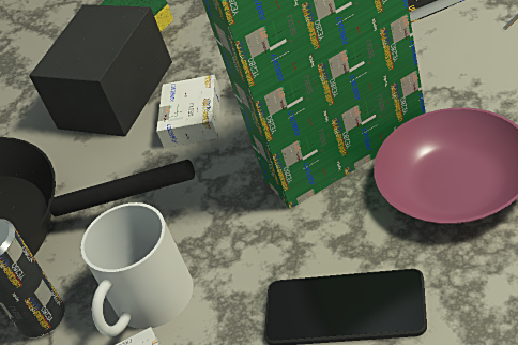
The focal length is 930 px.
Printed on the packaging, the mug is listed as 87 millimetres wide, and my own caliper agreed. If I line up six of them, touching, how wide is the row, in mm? Going by the figure you gave, it's 522 millimetres.
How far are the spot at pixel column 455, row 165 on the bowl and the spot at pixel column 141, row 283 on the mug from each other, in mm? 344 millimetres
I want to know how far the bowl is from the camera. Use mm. The camera is 952 millimetres from the bowl.
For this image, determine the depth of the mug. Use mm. The camera is 868 millimetres from the mug.
